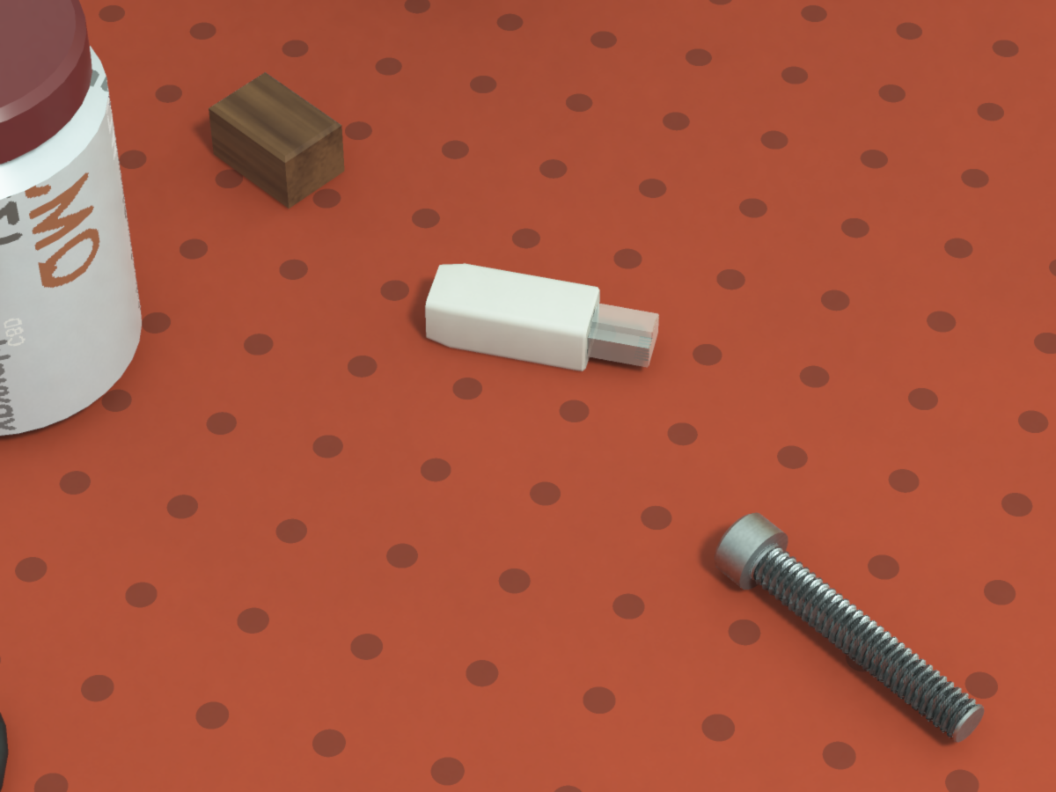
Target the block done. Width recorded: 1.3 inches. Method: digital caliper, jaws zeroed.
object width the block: 1.3 inches
